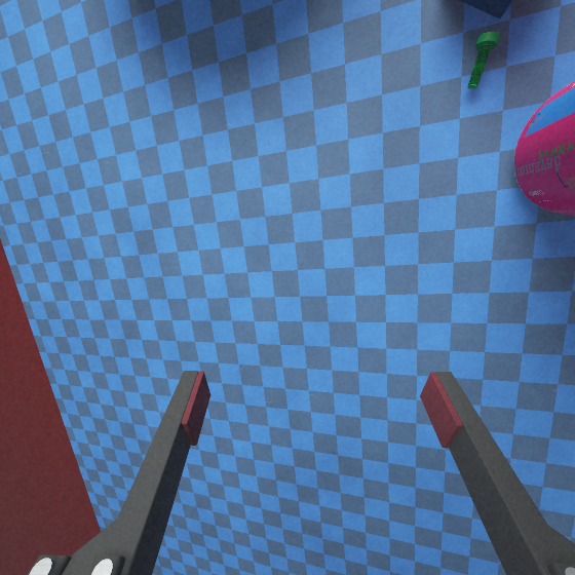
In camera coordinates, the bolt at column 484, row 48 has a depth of 13.6 centimetres.
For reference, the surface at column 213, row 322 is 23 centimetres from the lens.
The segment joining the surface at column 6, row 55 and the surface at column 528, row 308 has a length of 42.9 centimetres.
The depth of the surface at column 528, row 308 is 16.2 centimetres.
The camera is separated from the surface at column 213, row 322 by 23 centimetres.
